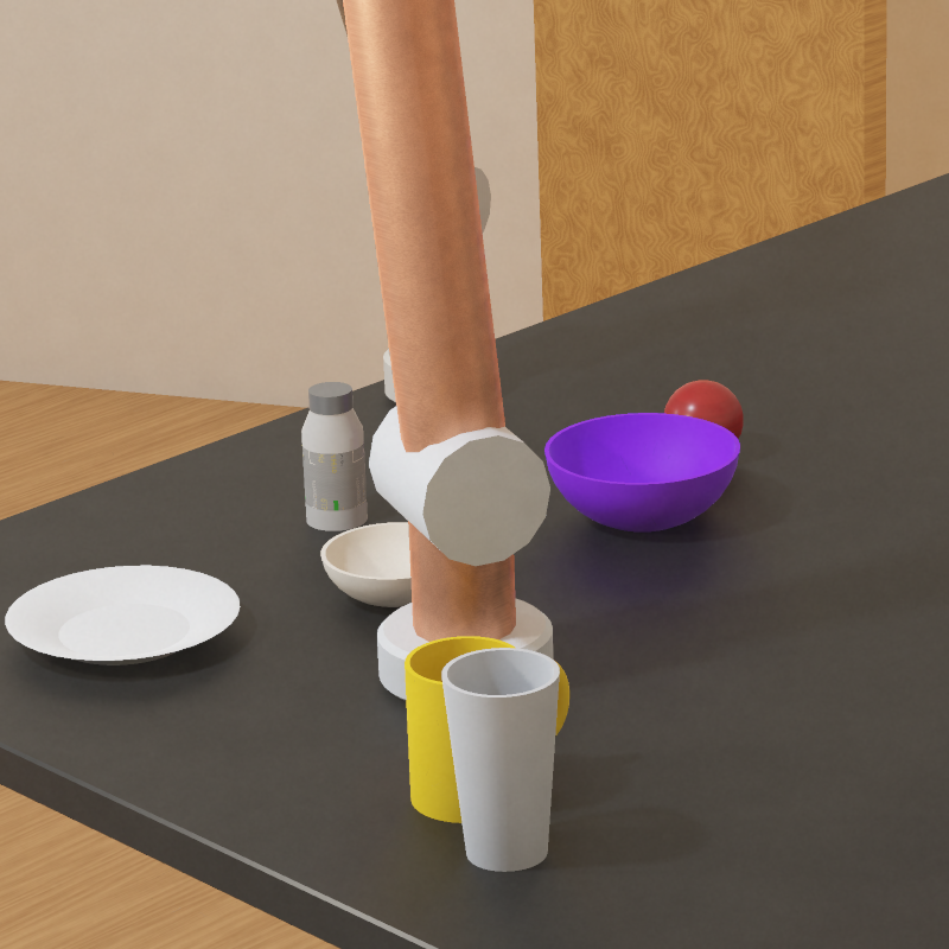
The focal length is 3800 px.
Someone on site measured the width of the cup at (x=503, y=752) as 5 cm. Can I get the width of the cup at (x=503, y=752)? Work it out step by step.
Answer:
Actual size ≈ 5.0 cm (your figure)
So the width is 5.0 cm.
